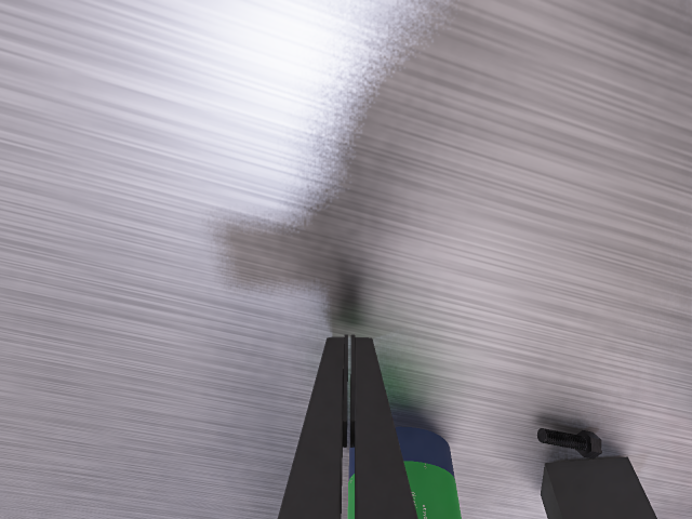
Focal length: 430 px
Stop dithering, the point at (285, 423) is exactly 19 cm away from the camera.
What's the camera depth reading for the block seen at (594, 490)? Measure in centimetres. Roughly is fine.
19
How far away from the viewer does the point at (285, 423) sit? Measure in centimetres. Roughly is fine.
19
